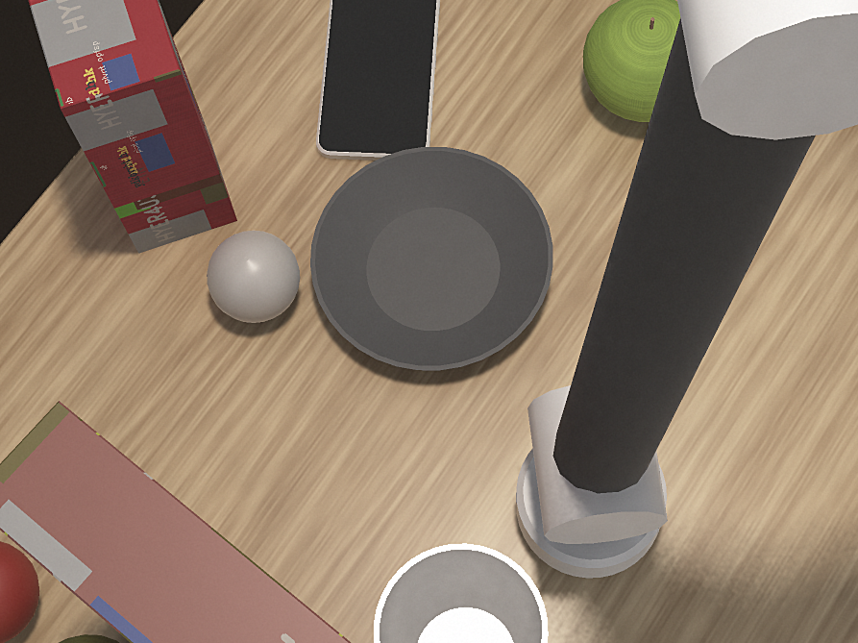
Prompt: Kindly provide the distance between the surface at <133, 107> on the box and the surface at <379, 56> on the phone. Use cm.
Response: My estimate is 24 centimetres.

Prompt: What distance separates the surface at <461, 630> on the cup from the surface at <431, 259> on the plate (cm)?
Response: My estimate is 23.4 centimetres.

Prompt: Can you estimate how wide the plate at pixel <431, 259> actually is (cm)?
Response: roughly 15 centimetres

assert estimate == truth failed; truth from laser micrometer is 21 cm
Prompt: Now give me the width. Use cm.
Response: 21 centimetres, as you mentioned.

